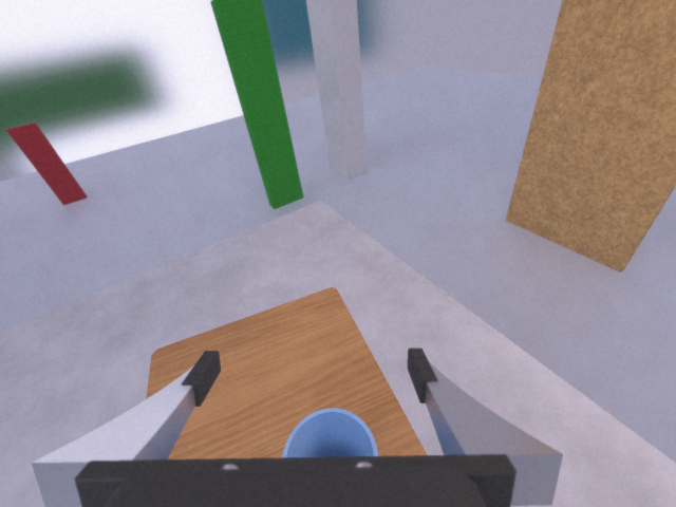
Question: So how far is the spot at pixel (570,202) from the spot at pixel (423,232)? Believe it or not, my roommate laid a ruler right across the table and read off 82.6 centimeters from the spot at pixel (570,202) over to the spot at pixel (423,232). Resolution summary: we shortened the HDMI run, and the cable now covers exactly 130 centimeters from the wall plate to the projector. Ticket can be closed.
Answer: From what you told me, 82.6 centimeters.

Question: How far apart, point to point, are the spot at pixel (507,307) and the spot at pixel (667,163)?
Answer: 88.8 centimeters

